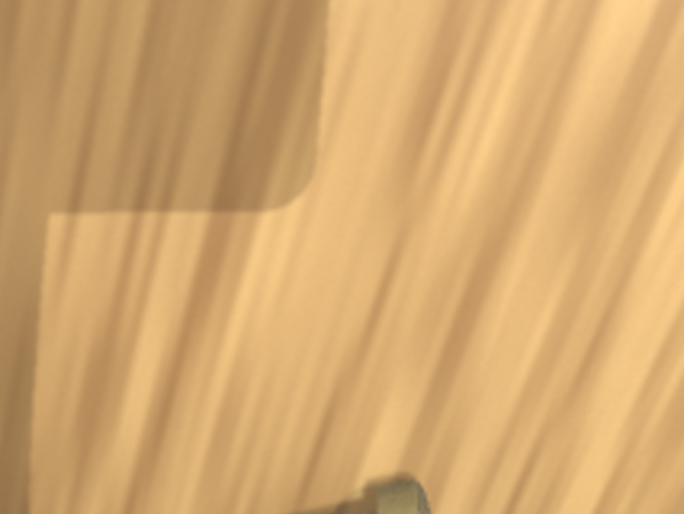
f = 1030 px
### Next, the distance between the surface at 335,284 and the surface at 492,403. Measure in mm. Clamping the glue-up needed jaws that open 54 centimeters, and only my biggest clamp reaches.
about 27 mm

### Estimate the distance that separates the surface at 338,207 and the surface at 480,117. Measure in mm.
about 20 mm

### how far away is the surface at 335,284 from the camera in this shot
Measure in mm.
about 129 mm

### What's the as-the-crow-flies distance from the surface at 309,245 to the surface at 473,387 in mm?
about 29 mm

